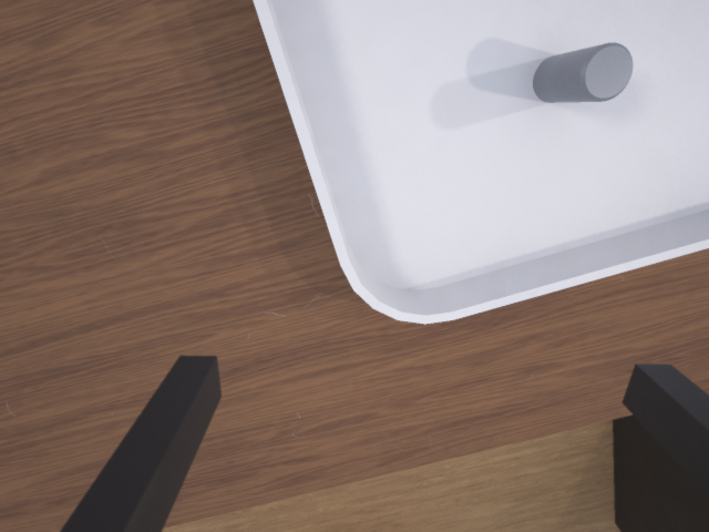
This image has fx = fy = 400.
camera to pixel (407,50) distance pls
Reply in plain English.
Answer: Estimated at 202 millimeters.
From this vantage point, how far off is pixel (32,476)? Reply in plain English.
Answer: The depth is 294 millimeters.
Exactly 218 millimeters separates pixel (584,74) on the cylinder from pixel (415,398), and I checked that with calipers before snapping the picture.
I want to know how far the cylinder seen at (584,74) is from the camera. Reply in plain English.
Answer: 168 millimeters from the camera.
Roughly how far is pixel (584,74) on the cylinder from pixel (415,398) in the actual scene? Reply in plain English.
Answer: Based on your figure, 218 millimeters.
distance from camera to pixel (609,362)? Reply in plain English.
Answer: 284 millimeters from the camera.
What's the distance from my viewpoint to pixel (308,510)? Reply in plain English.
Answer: It's 1338 millimeters away.
